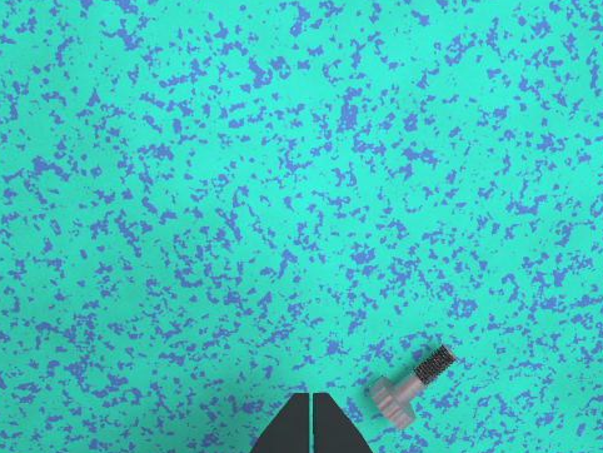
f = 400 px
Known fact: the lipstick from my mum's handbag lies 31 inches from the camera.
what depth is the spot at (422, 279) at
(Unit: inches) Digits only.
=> 6
